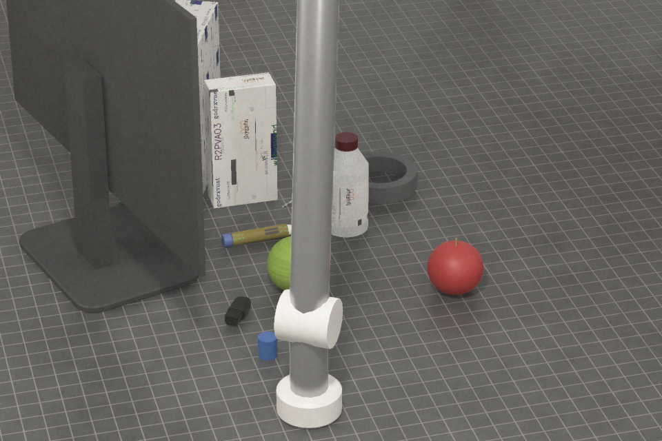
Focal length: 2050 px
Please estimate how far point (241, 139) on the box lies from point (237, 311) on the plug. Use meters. 0.3
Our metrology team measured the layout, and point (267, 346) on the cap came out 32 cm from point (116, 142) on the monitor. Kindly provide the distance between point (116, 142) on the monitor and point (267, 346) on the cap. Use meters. 0.32
